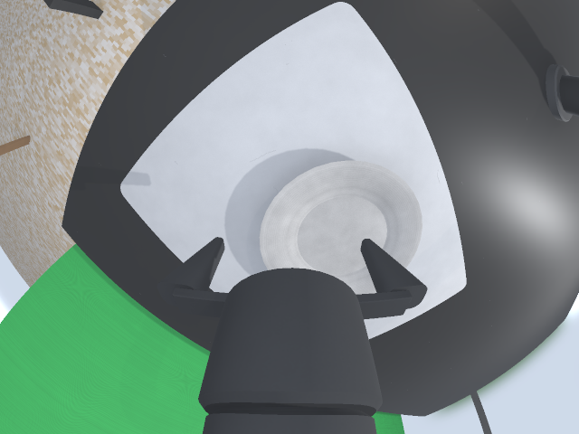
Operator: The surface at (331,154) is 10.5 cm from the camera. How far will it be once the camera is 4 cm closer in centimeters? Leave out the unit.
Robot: 6.5
